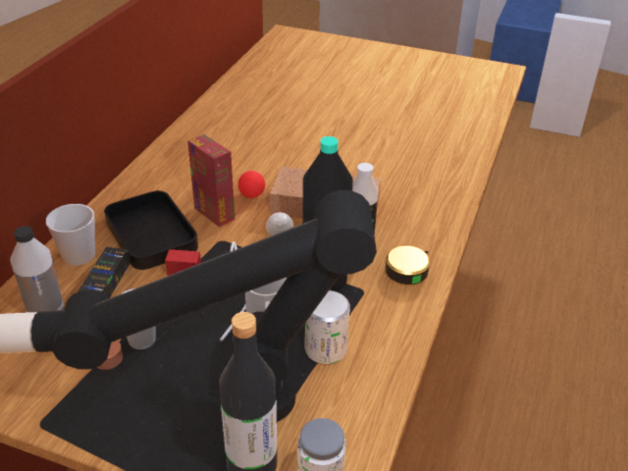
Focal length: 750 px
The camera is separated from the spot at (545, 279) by 2.526 meters.
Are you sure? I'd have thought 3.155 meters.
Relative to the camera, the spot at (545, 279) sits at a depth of 2.526 meters.
